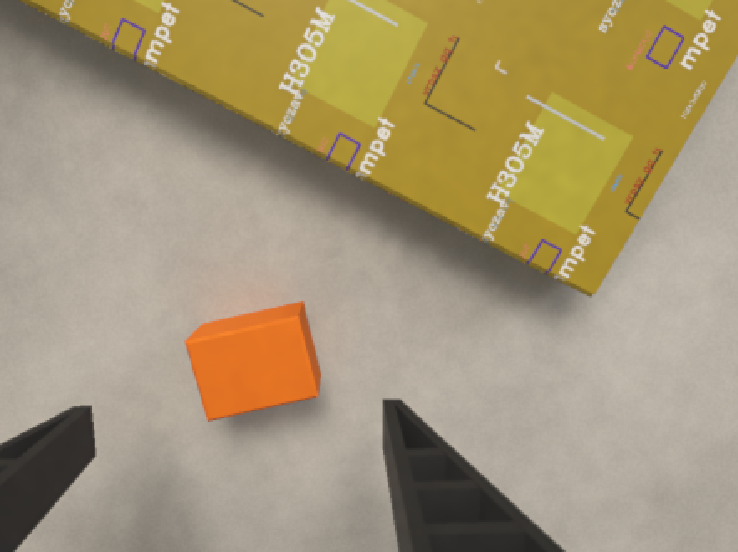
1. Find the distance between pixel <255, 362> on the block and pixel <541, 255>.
3.1 inches.
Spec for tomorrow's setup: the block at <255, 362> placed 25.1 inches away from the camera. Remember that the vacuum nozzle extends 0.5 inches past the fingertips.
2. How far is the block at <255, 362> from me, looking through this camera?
5.5 inches.
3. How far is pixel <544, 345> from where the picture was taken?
6.4 inches.
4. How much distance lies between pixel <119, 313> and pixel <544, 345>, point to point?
4.9 inches.
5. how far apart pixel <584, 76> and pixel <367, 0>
2.2 inches.
